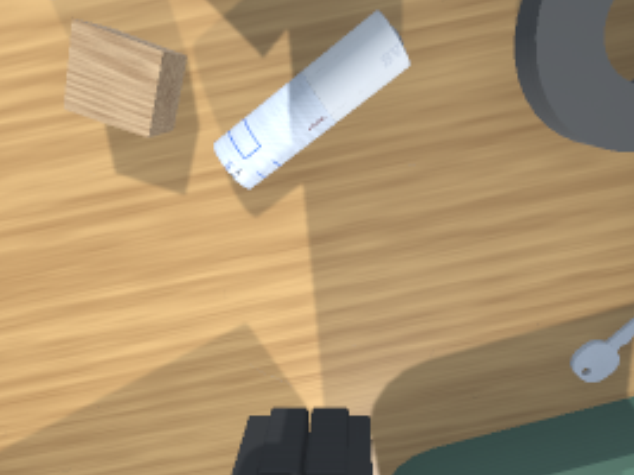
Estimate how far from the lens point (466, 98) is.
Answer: ~16.8 cm
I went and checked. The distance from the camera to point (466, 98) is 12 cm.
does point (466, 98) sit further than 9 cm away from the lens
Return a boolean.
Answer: true
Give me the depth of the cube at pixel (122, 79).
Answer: ~10.6 cm
